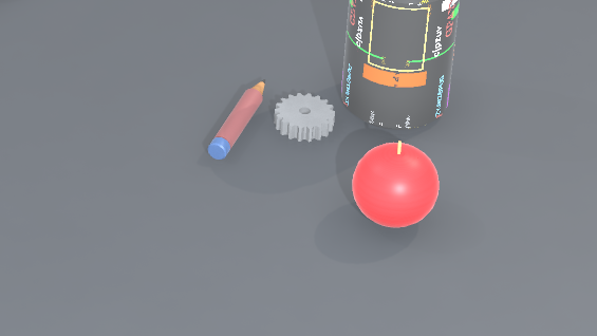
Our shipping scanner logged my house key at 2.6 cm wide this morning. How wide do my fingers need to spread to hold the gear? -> about 4 cm
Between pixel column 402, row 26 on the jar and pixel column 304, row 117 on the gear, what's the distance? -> about 11 cm
